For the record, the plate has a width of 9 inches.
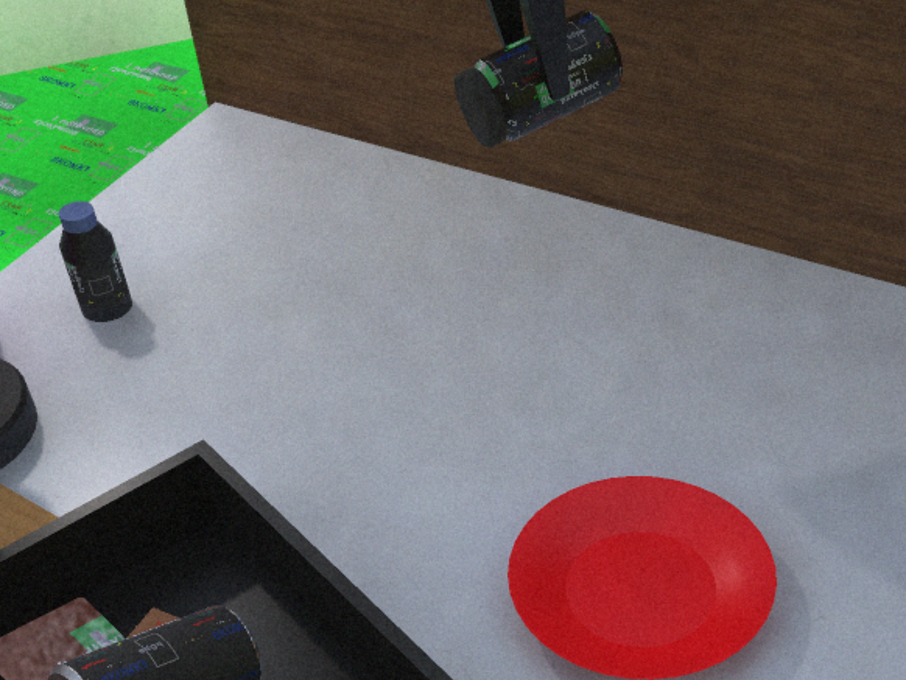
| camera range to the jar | 45 inches |
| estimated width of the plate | 9 inches |
